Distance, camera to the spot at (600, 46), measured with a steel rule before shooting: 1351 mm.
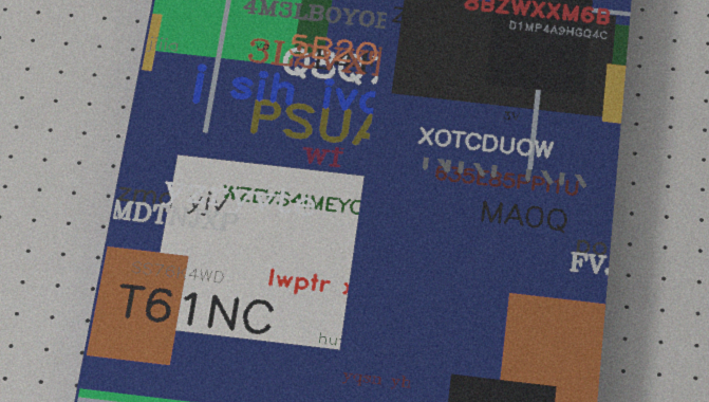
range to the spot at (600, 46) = 1351 mm
